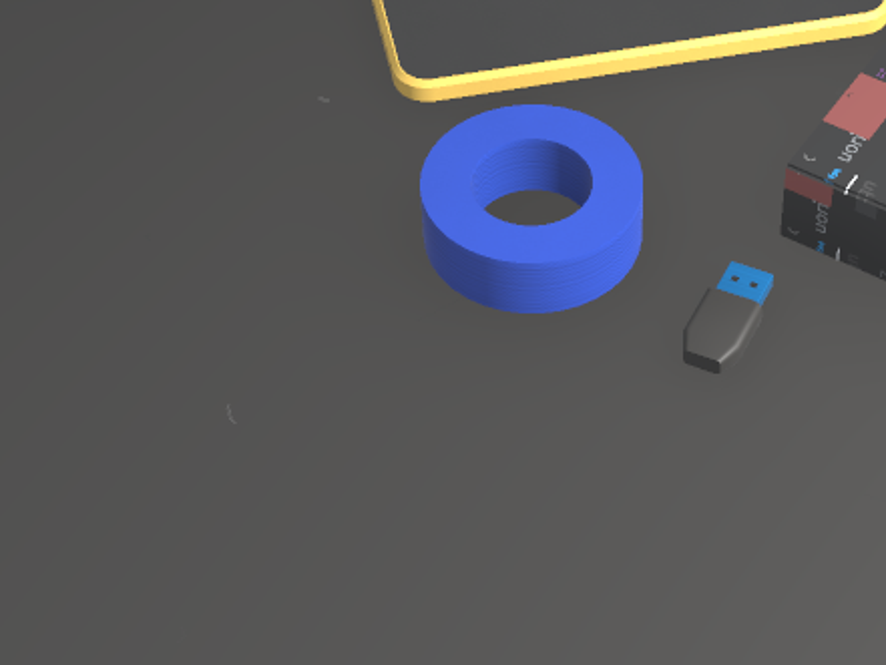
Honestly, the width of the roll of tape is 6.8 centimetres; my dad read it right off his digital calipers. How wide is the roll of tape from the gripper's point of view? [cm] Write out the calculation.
Real size ≈ 6.8 cm, as given
There's nothing to calculate: the width is 6.8 cm.
